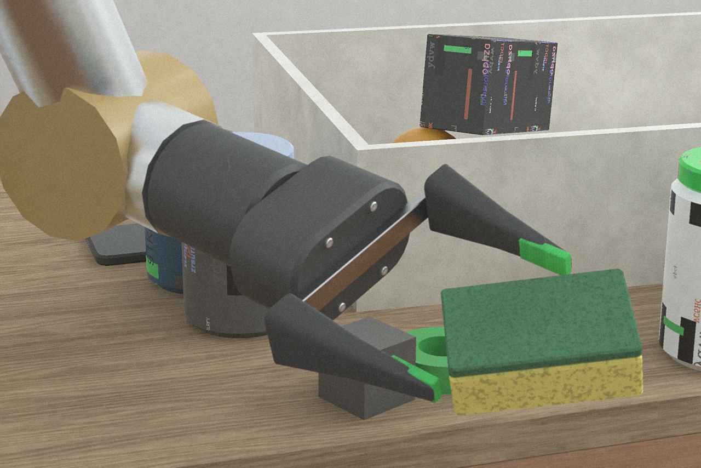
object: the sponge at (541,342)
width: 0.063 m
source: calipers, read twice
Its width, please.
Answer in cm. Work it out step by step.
Real size ≈ 6.3 cm (as stated)
No estimate is needed, so the answer is 6.3 cm.
